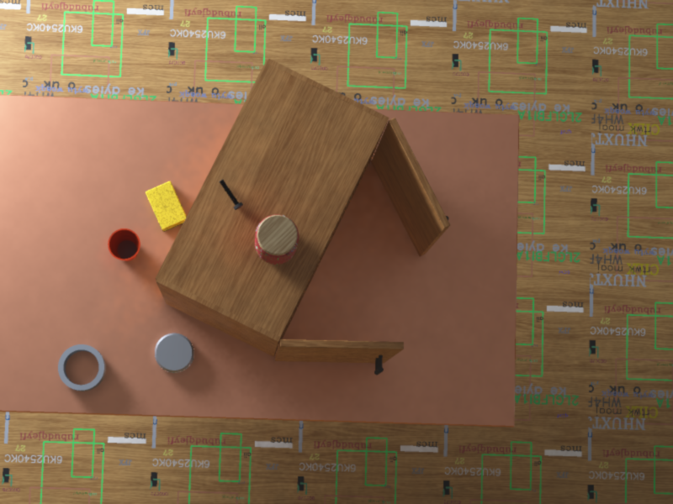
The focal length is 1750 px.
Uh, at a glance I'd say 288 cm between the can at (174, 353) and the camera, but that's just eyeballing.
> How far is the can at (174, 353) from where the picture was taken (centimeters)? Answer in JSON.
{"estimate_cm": 379}
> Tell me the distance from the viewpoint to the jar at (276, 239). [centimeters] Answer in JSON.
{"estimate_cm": 325}
